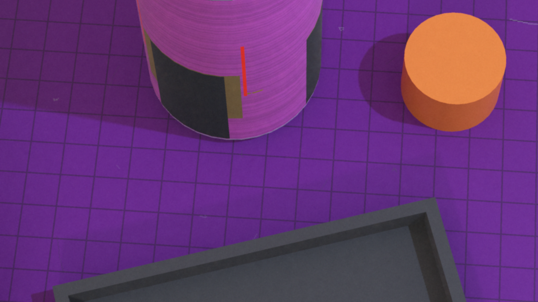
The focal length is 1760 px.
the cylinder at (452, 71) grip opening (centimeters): 3.7
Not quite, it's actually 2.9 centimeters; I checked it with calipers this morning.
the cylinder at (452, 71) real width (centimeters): 2.9
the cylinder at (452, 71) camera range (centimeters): 51
